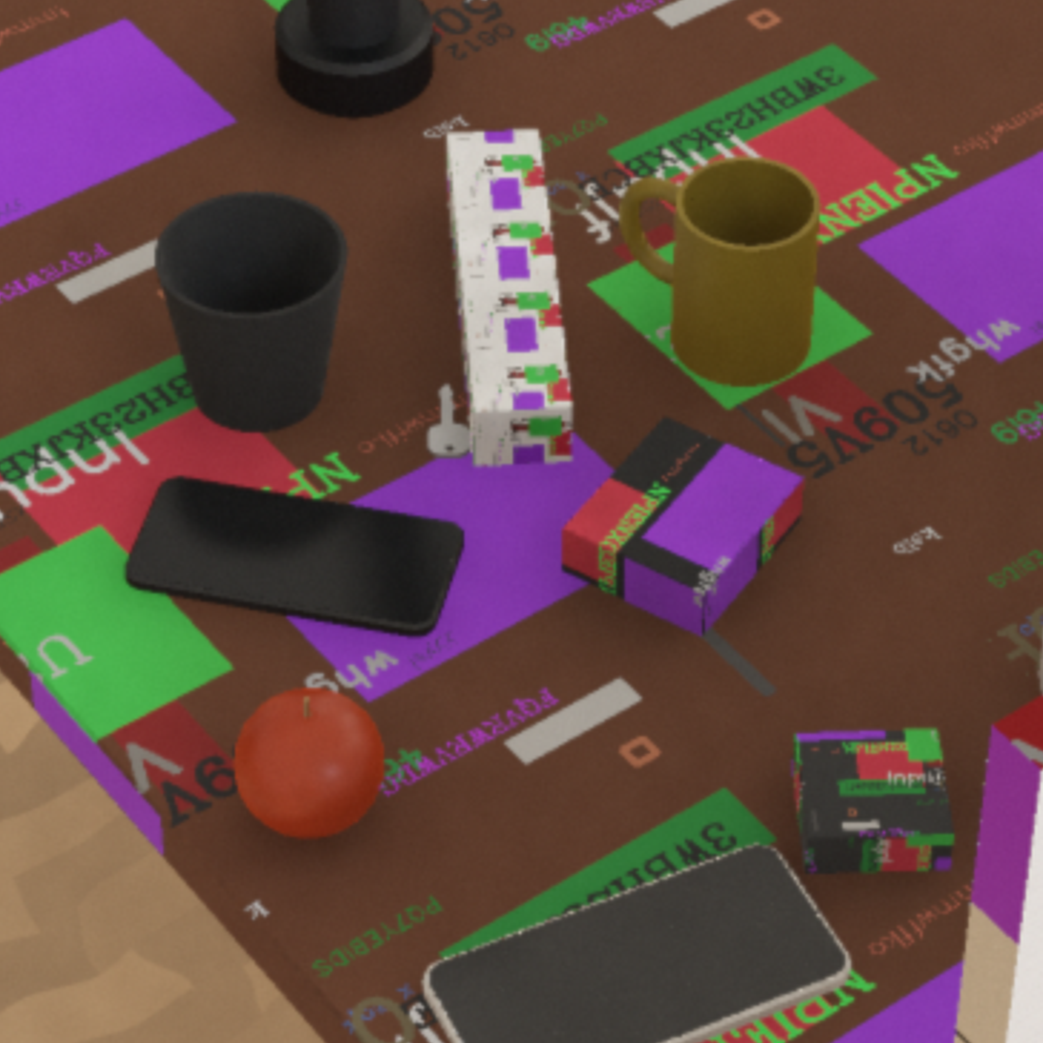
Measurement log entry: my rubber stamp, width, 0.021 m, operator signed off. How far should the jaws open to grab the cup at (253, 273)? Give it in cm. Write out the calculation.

Distance from the camera: about 179.2 cm
Endpoints: (170, 312), (336, 312)
Size in pixels = 336 - 170 = 166 px
Focal length: about 3990 px
Real size = distance from the camera * size in pixels / focal length = 179.2 * 166 / 3990 = 7.5 cm
